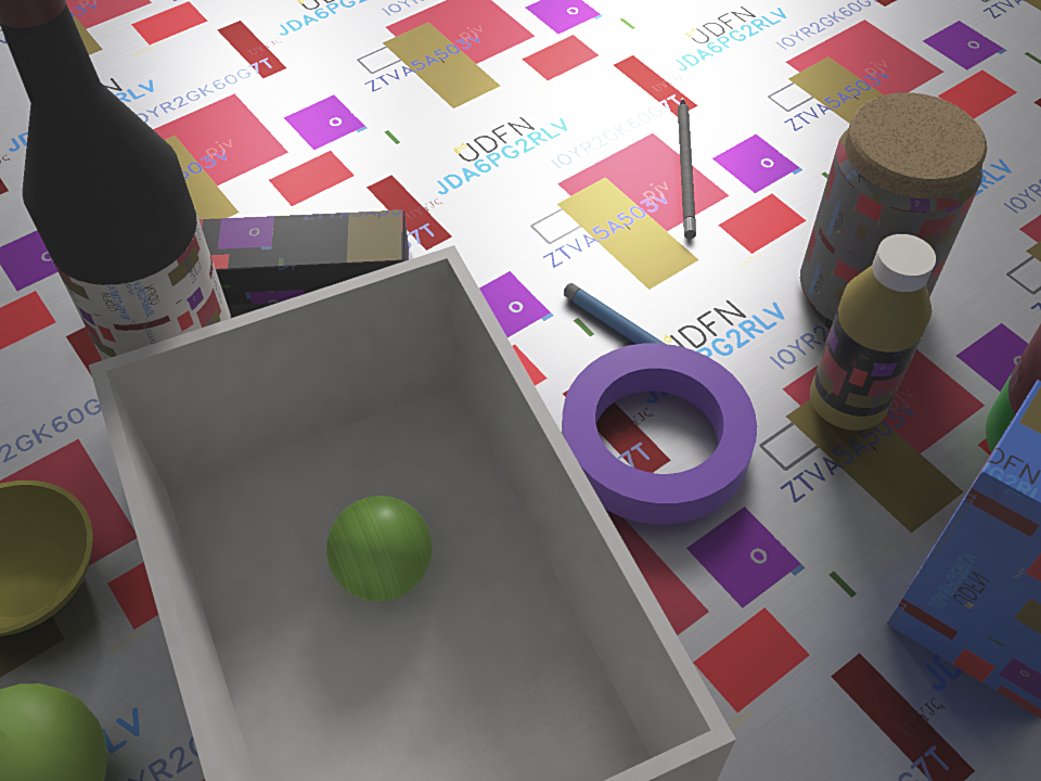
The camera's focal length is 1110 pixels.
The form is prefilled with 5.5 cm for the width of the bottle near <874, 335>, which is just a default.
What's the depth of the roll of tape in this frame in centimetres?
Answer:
Around 68.6 cm
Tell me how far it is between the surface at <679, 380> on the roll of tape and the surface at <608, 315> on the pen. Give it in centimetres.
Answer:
Around 7 cm
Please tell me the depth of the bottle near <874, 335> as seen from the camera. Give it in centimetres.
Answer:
Around 61.3 cm
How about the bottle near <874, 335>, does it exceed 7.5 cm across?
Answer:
No
